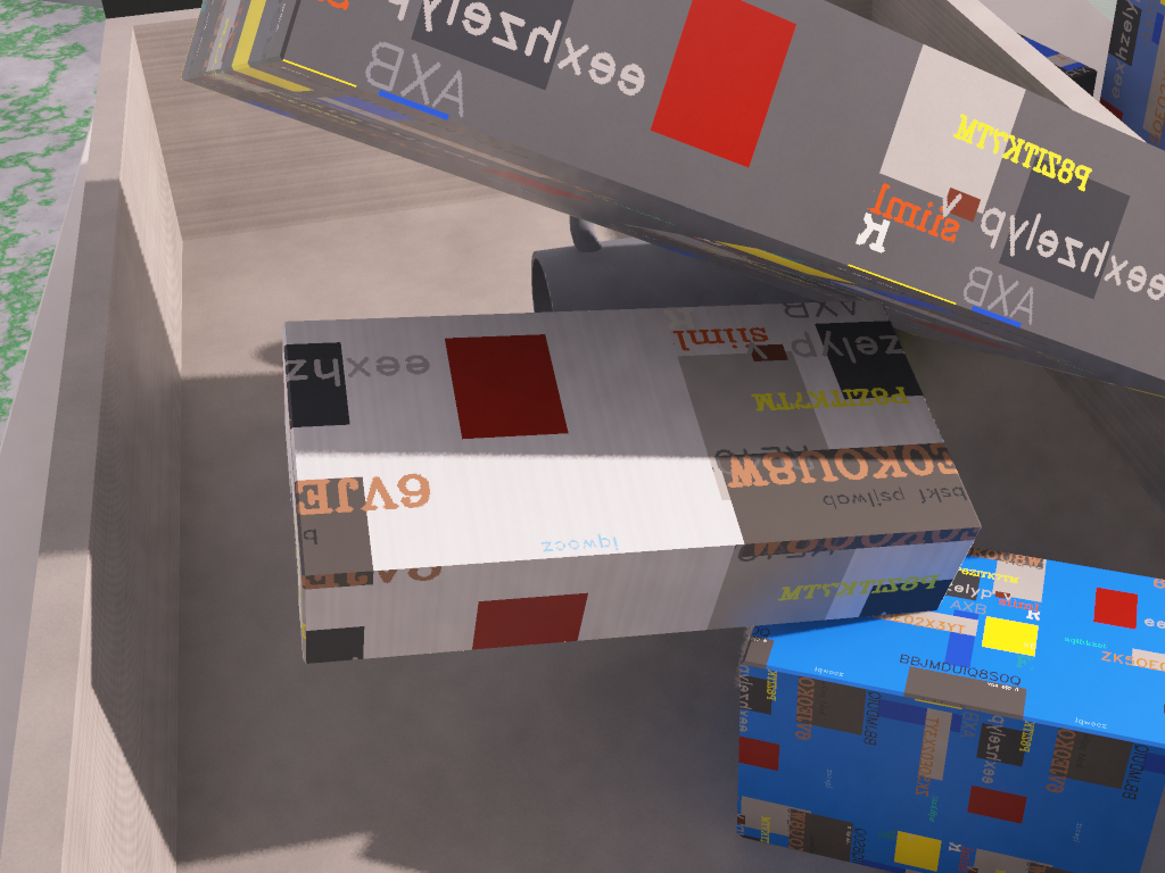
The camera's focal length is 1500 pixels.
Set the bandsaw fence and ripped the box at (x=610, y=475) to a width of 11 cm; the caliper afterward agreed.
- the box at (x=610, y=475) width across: 11 cm
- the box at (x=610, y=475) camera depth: 45.9 cm
